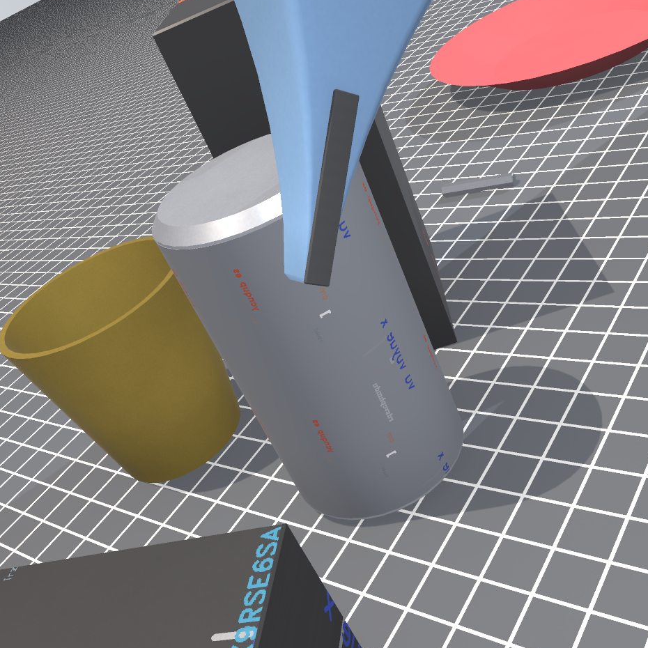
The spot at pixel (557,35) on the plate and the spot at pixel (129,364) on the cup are 18 inches apart.
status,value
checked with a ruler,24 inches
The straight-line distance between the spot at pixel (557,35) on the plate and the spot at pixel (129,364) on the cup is 24 inches.
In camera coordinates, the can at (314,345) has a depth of 12 inches.
